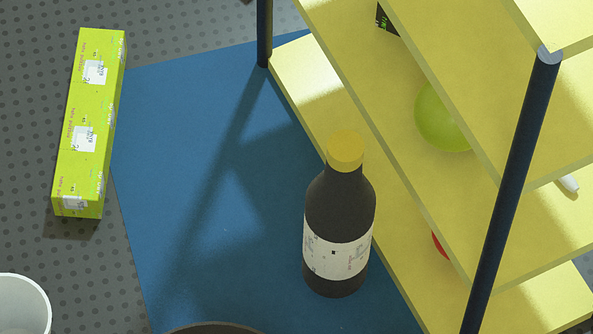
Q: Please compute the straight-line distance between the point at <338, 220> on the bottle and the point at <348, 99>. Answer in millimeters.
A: ~238 mm
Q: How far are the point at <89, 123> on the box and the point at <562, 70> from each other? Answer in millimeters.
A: ~522 mm
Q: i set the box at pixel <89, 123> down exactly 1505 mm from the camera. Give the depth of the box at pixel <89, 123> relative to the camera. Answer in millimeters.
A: 1505 mm
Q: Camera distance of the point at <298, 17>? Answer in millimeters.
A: ~1612 mm
